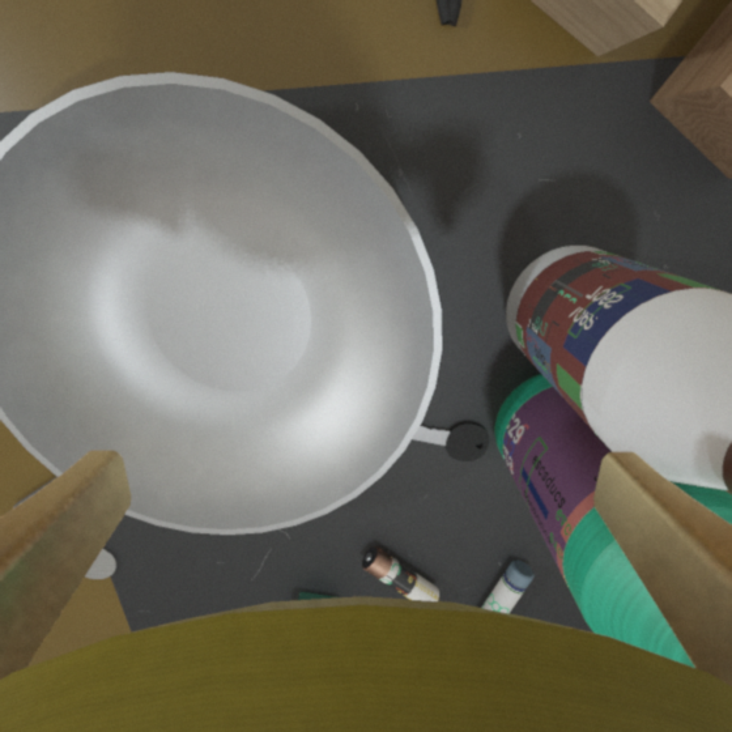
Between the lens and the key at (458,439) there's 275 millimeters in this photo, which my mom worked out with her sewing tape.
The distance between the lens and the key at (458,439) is 275 millimeters.
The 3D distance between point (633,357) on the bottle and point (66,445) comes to 247 millimeters.
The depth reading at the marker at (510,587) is 307 millimeters.
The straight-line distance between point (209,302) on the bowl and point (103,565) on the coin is 197 millimeters.
